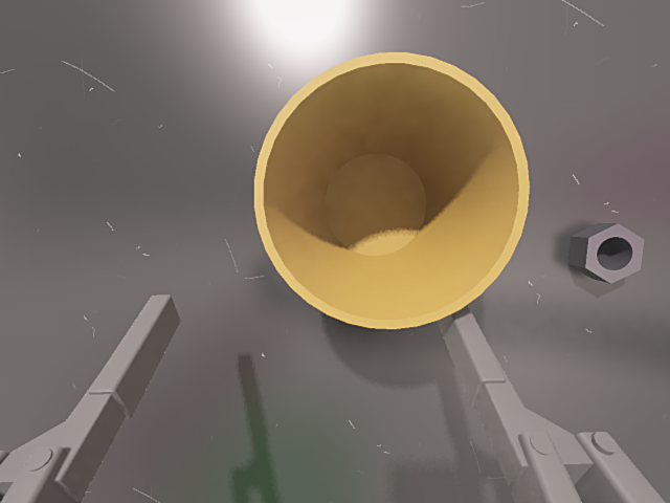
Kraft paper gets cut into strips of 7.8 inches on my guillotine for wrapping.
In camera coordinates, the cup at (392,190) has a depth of 6.8 inches.
